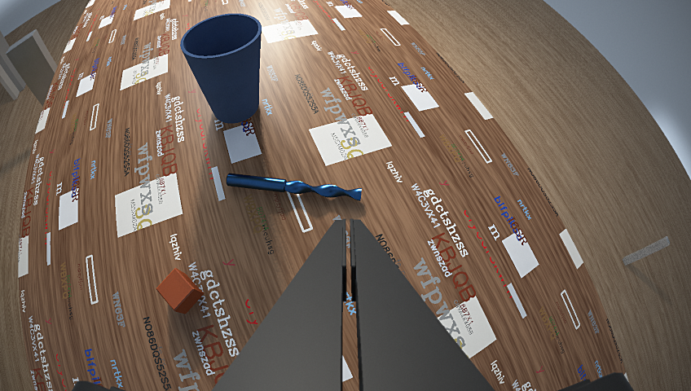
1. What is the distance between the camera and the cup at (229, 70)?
236 millimeters.
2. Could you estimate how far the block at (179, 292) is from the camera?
201 millimeters.
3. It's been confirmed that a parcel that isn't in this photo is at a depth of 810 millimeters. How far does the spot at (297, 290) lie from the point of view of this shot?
90 millimeters.
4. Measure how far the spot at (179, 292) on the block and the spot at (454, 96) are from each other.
390 millimeters.
